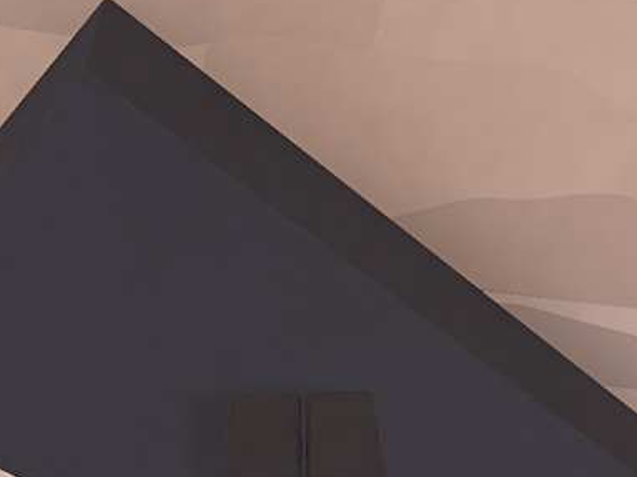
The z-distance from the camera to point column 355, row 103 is 17.3 cm.
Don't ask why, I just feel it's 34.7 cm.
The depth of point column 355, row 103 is 17.3 cm.
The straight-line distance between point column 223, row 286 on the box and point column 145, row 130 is 3.4 cm.
